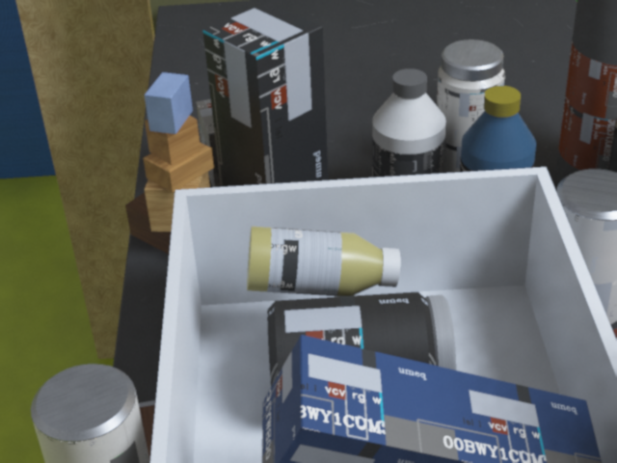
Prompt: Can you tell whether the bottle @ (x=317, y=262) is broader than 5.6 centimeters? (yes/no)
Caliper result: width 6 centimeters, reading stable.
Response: Yes

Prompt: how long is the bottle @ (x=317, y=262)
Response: About 14.6 centimeters

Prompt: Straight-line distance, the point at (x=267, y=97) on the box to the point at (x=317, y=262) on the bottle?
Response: About 21.9 centimeters

